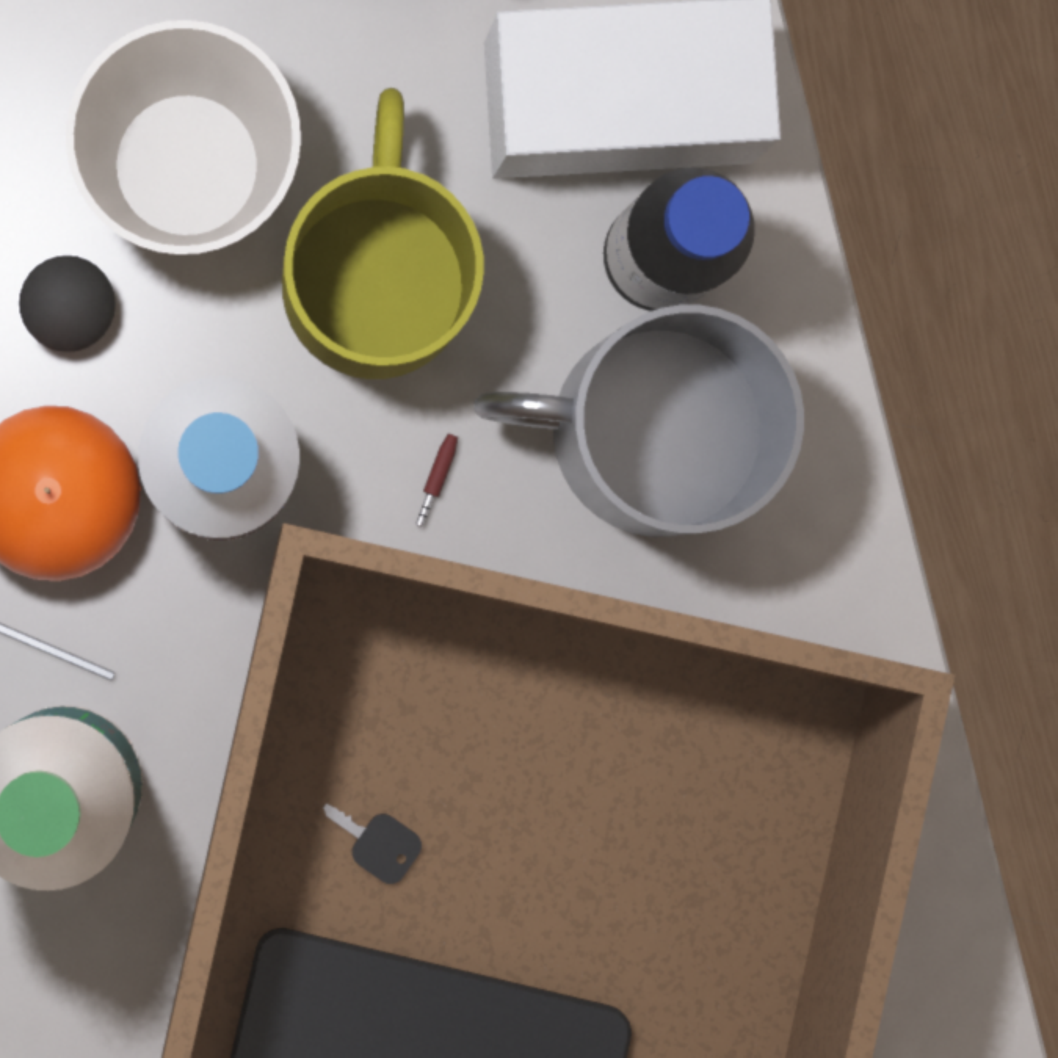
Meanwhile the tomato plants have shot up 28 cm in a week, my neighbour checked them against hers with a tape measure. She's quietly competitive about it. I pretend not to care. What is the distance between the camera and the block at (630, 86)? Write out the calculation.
Actual size ≈ 11.3 cm
Edge pixels: (488, 95), (776, 79)
Apparent size = sqrt((776 - 488)^2 + (95 - 79)^2) = 288 px
Focal length ≈ 3330 px
Depth = focal length * actual size / apparent size = 3330 * 11.3 / 288 = 130.7 cm
